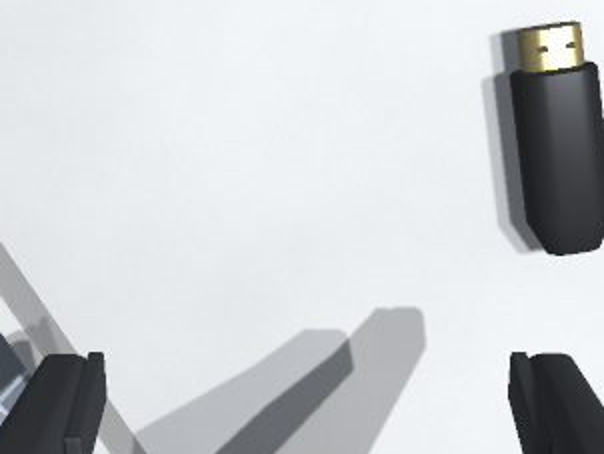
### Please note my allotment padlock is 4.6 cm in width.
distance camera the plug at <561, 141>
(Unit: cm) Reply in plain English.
The plug at <561, 141> has a depth from the camera of 21.4 cm.

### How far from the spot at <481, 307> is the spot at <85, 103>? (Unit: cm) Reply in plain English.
Between the spot at <85, 103> and the spot at <481, 307>, the distance is 8.3 cm.

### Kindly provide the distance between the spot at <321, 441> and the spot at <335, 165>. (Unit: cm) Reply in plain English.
The spot at <321, 441> and the spot at <335, 165> are 5.3 cm apart.

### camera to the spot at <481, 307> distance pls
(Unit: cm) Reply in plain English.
The distance from the camera to the spot at <481, 307> is 23.1 cm.

